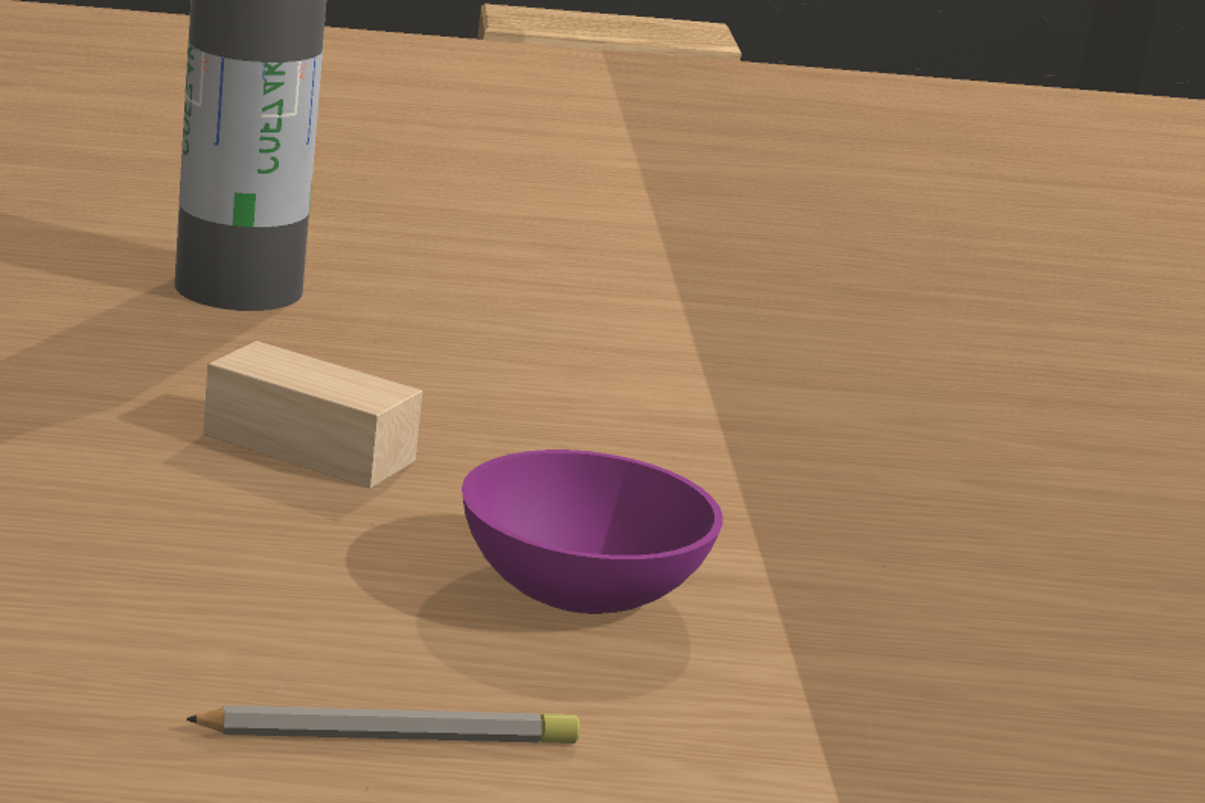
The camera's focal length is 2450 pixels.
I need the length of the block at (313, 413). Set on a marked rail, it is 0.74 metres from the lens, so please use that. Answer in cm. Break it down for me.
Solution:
Distance from the camera ≈ 74.0 cm, as given
Edge pixels: (207, 382), (416, 445)
Apparent span = √((416 − 207)² + (445 − 382)²) = 218 px
Real span = distance from the camera × apparent span / focal length = 74.0 × 218 / 2450 = 6.6 cm
